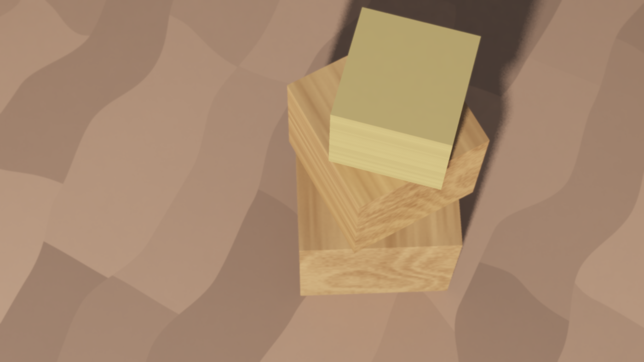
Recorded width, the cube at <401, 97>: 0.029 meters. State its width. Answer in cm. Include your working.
Physical span = 2.9 cm (your figure)
So the width is 2.9 cm.
